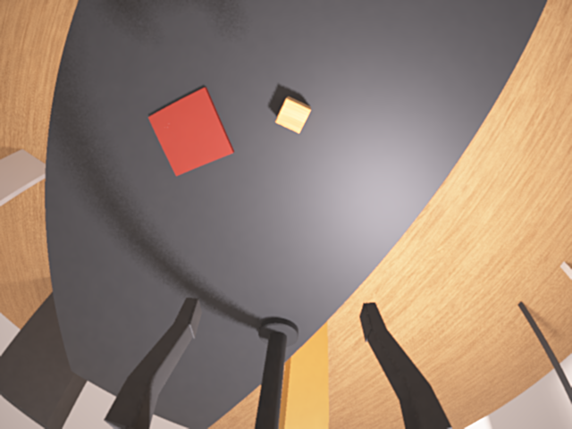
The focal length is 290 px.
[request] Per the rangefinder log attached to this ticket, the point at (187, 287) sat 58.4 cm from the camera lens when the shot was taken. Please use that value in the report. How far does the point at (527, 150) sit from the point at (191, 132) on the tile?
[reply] 172.7 cm.
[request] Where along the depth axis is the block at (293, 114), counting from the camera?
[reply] 36.8 cm.
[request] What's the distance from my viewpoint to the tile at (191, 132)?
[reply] 41.7 cm.
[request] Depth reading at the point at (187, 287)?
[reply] 58.4 cm.
